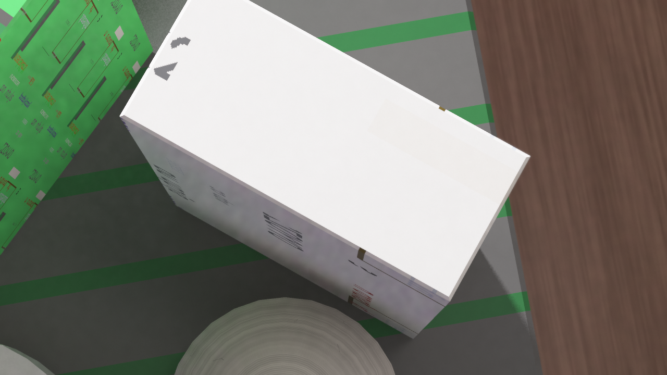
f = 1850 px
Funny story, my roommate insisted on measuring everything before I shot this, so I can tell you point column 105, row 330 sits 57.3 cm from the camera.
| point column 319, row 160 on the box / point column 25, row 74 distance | 9.5 cm. |
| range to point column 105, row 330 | 57.3 cm. |
